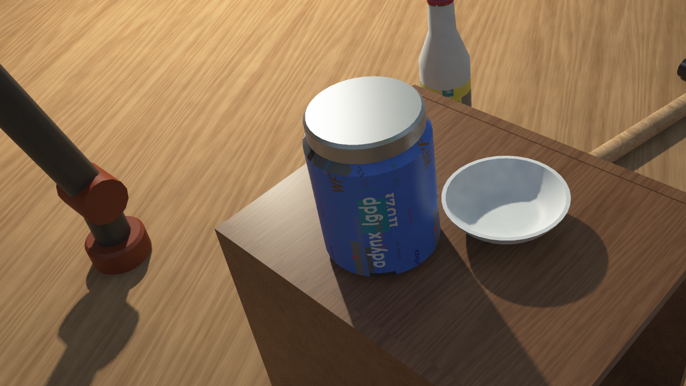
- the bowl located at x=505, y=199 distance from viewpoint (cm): 52.6
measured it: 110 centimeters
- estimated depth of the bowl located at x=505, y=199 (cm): 110
